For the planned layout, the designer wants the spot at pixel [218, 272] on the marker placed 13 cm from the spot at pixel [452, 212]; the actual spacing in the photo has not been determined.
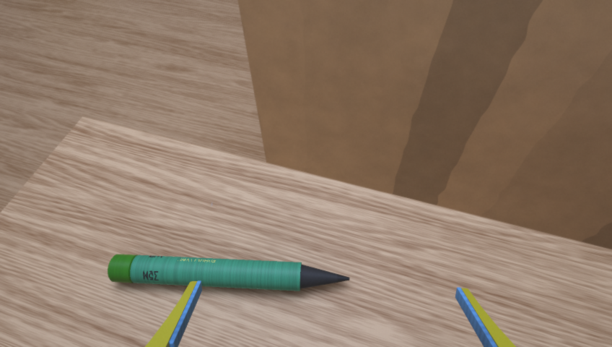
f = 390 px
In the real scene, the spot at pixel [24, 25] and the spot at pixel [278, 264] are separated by 190 cm, point to point.
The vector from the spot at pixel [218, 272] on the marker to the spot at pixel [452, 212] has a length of 15 cm.
